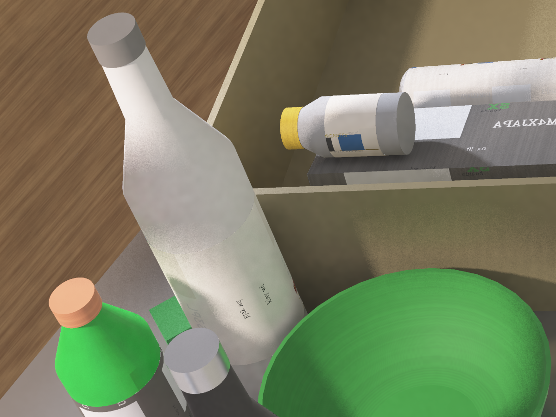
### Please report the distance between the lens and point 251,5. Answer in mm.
1630

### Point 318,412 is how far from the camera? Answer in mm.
1024

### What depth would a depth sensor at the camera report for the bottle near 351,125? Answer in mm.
1068

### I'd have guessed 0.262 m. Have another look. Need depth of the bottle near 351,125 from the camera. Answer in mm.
1068

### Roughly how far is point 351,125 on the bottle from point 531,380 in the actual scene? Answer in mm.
218

